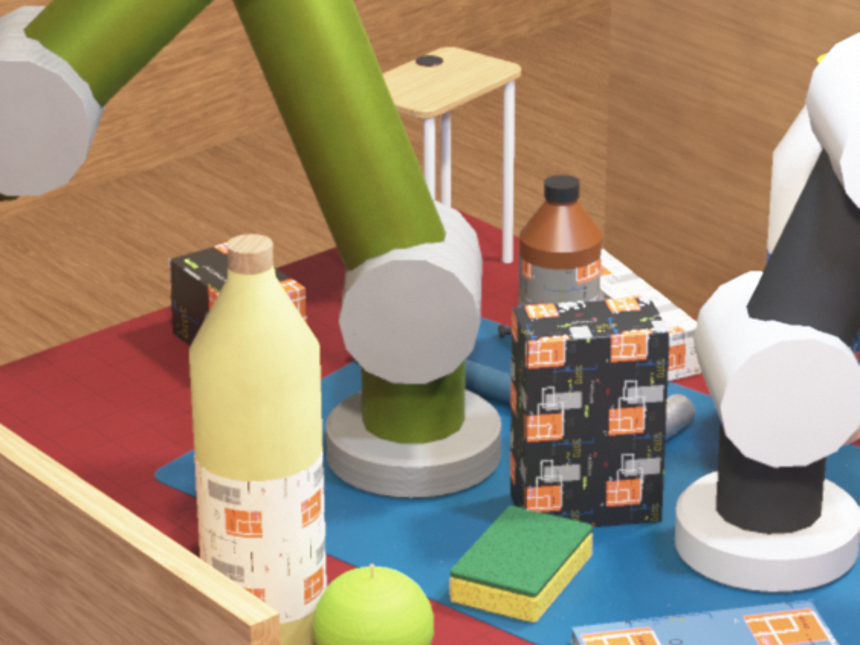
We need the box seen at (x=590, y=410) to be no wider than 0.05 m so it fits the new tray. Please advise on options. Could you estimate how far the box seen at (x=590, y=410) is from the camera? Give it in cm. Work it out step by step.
Physical span: about 11.5 cm
Edge pixels: (510, 409), (664, 412)
Apparent span = sqrt((664 - 510)^2 + (412 - 409)^2) = 154 px
Focal length: about 2610 px
Distance = focal length * physical span / apparent span = 2610 * 11.5 / 154 = 194.9 cm
